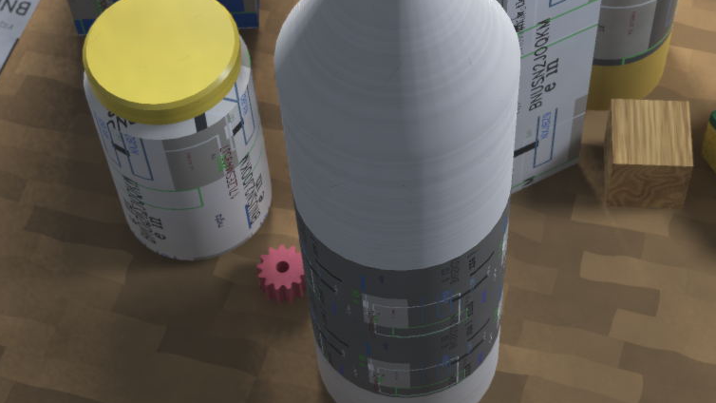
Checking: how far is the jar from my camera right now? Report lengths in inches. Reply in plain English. Somewhere near 25.4 inches.
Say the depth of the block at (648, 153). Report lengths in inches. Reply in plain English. 28.8 inches or so.
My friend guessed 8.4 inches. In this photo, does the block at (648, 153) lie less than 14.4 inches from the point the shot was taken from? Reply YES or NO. NO
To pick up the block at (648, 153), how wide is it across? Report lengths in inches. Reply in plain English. Around 1.8 inches, I'd say.
